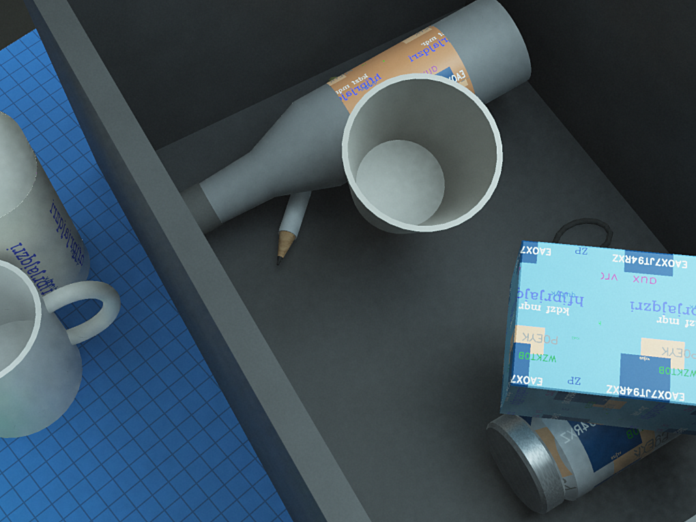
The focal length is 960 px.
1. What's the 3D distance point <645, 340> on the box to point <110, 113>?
Close to 256 mm.
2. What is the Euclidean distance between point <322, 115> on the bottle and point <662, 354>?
248 mm or so.
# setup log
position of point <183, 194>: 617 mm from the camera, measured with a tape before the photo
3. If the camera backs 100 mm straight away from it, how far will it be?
That would be 717 mm.
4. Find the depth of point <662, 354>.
That's 456 mm.
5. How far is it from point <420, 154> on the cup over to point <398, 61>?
It comes to 61 mm.
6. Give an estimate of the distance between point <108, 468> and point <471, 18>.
Straight line: 363 mm.
